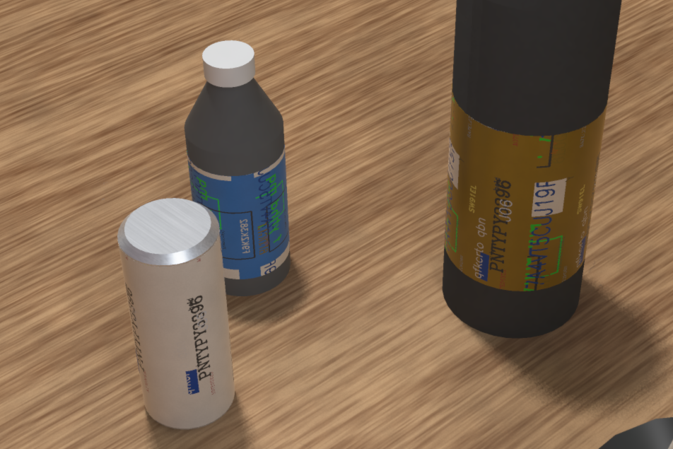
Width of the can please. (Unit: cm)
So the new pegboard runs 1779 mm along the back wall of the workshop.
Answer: Just about 5.1cm.
